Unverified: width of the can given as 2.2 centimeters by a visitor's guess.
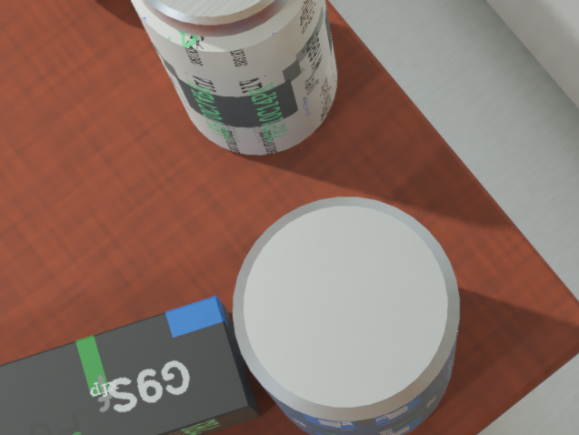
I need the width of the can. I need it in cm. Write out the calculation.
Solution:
Distance: about 51.4 cm
Edge pixels: (265, 389), (441, 248)
Span in pixels = sqrt((441 - 265)^2 + (389 - 248)^2) = 226 px
Focal length: about 1590 px
Real span = distance * span in pixels / focal length = 51.4 * 226 / 1590 = 7.3 cm
